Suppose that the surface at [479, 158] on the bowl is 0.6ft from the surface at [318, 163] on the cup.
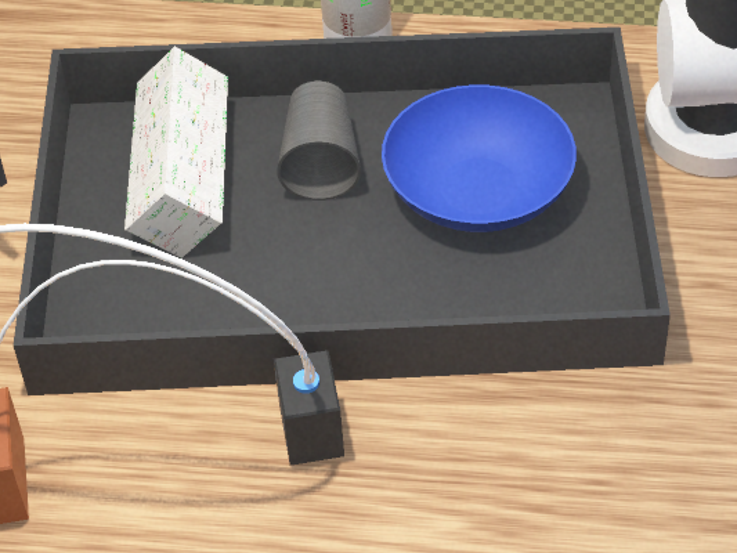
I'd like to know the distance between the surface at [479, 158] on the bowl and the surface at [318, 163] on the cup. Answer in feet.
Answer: 0.6ft.
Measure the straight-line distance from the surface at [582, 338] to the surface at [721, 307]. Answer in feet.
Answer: 0.6ft.
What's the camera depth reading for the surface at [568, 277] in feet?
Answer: 6.4ft.
